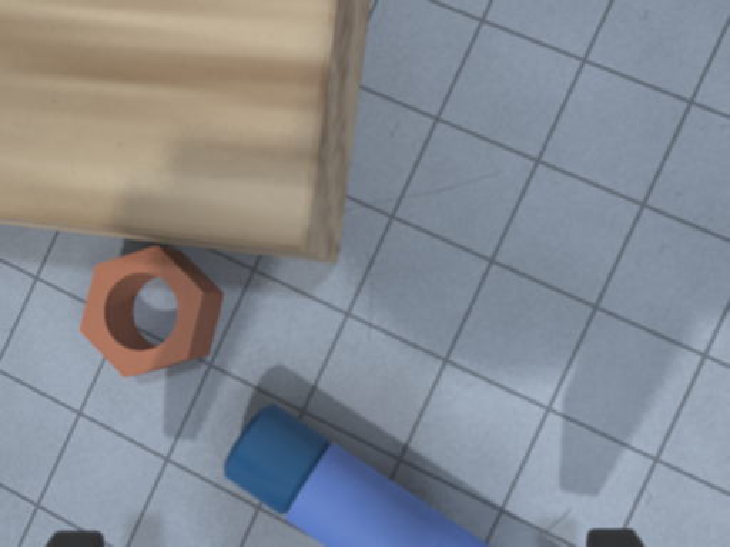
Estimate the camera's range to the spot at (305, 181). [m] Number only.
0.089

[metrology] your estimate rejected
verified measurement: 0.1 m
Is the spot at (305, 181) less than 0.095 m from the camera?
no

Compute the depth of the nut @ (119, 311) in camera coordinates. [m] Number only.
0.129

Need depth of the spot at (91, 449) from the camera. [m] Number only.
0.134

